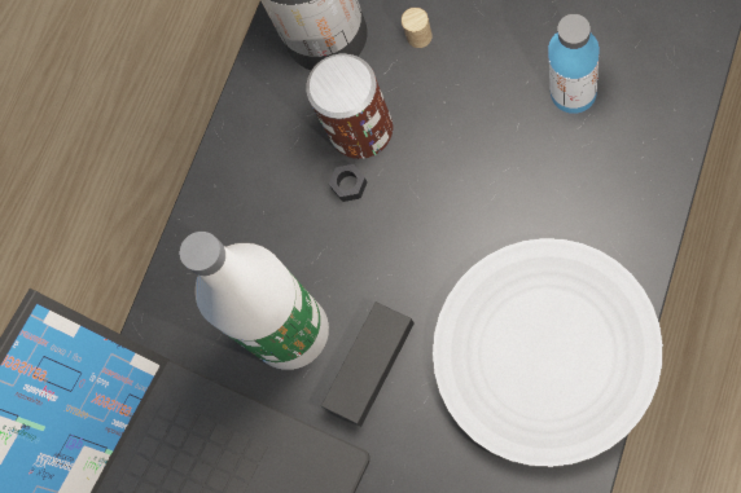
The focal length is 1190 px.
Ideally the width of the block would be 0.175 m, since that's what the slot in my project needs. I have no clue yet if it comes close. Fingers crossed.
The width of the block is 0.042 m.
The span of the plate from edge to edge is 0.218 m.
